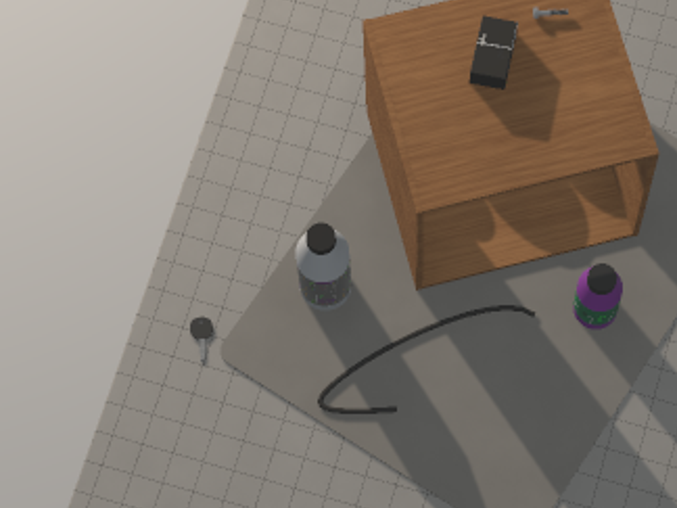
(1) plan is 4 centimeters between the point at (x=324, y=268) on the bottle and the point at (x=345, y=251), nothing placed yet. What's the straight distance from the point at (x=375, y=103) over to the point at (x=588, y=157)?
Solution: 26 centimeters
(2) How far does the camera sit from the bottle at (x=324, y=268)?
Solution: 246 centimeters
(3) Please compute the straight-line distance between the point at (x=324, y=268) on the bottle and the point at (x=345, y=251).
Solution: 3 centimeters
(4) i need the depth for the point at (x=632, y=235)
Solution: 258 centimeters
